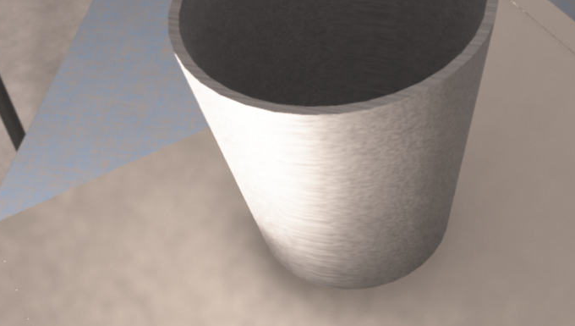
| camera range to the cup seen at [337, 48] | 33.2 cm |
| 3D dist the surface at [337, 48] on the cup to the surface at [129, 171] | 9.1 cm |
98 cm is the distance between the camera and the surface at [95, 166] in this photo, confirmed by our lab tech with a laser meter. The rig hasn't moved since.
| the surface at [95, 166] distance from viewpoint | 98 cm |
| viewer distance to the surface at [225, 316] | 31.7 cm |
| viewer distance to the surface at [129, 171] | 36.6 cm |
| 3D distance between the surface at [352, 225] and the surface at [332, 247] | 1.4 cm |
